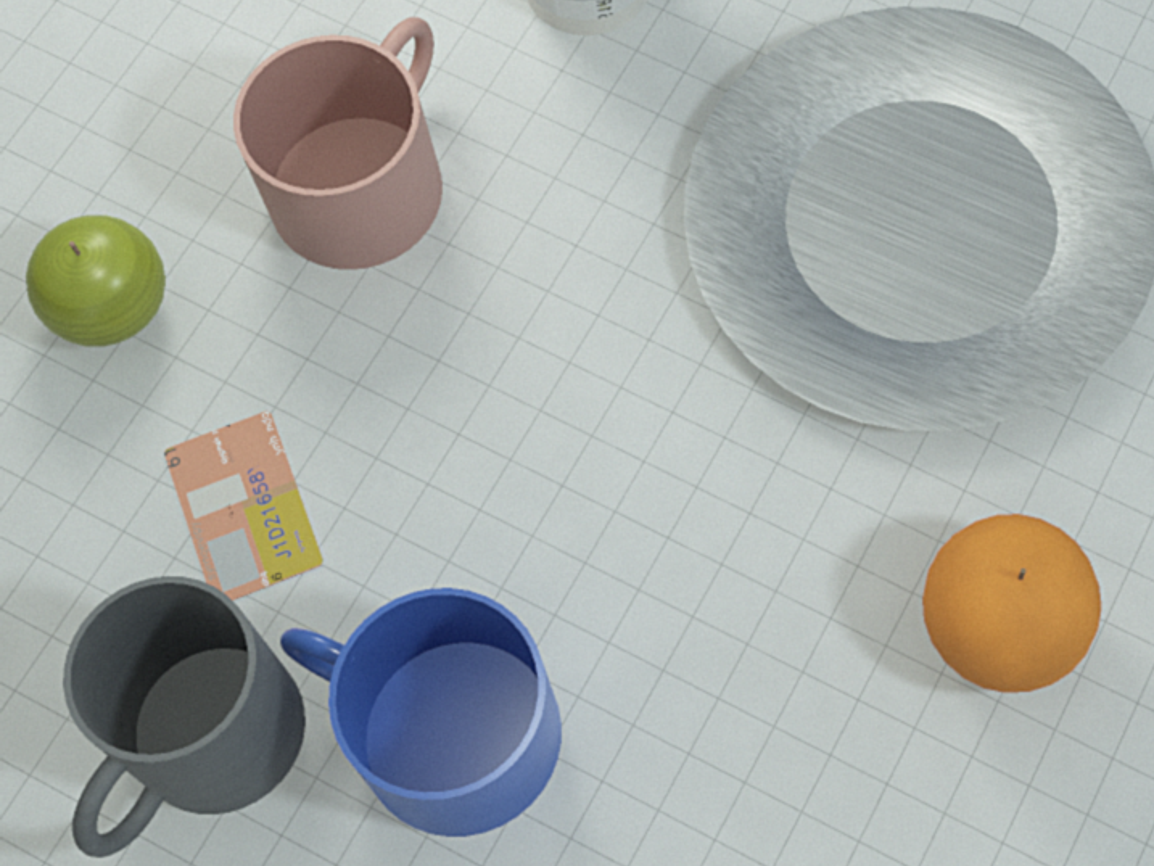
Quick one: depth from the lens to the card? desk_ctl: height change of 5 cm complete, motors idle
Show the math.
Actual size ≈ 5.3 cm
Edge pixels: (188, 527), (296, 489)
Size in pixels = √((296 − 188)² + (527 − 489)²) = 114 px
Focal length ≈ 2100 px
Distance from the camera = focal length × actual size ÷ size in pixels = 2100 × 5.3 ÷ 114 = 97.6 cm
